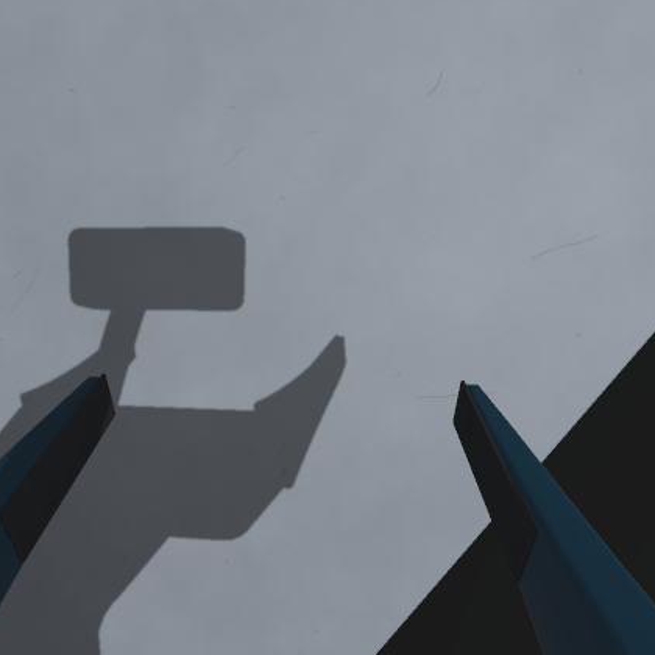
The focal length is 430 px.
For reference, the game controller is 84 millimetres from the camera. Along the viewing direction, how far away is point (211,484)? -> It's 216 millimetres away.
